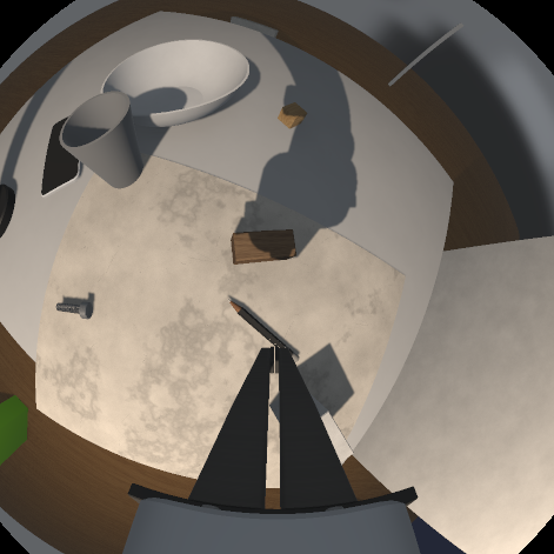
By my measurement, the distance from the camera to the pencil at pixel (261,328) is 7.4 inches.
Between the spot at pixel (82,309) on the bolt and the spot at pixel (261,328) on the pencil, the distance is 6.4 inches.
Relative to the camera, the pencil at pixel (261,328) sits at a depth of 7.4 inches.
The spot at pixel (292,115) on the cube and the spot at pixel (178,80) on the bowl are 6.1 inches apart.
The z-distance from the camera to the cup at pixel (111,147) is 4.1 inches.
